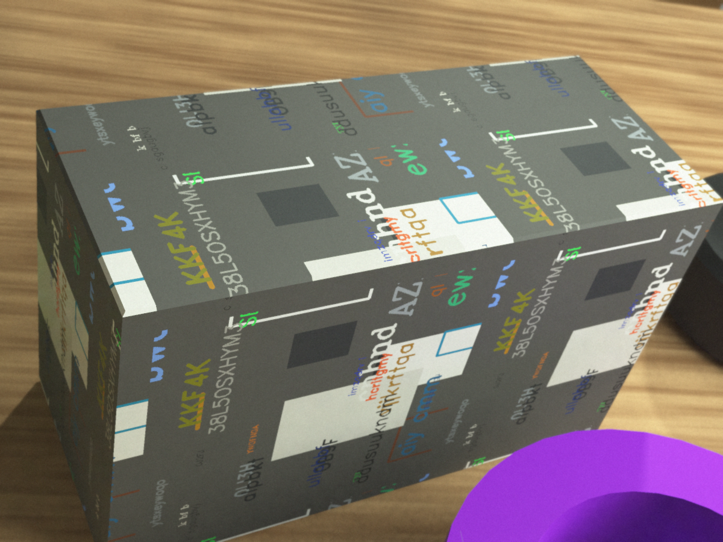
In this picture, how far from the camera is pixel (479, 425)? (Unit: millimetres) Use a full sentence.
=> Relative to the camera, pixel (479, 425) sits at a depth of 306 mm.
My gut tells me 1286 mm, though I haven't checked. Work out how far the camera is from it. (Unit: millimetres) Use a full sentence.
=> The camera is separated from pixel (479, 425) by 306 mm.
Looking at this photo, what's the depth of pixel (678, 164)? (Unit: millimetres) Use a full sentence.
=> The camera is separated from pixel (678, 164) by 288 mm.
